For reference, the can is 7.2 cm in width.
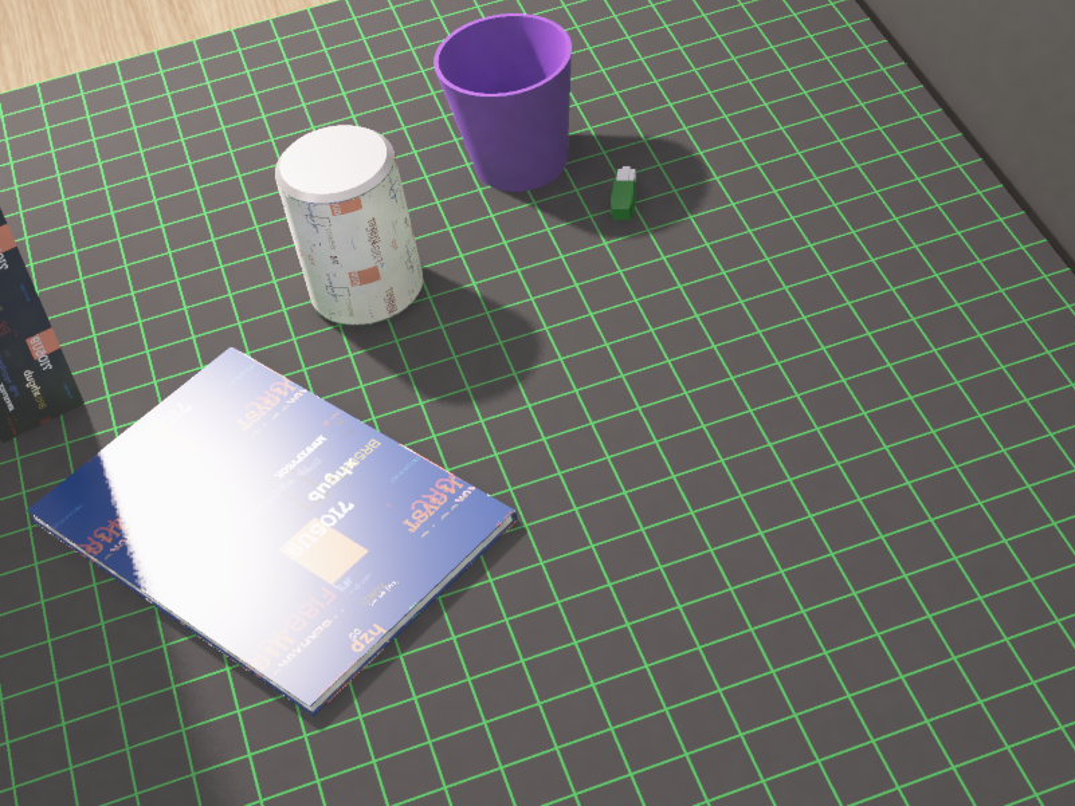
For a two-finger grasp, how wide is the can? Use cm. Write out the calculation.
True size = 7.2 cm, as given
There's nothing to calculate: the width is 7.2 cm.
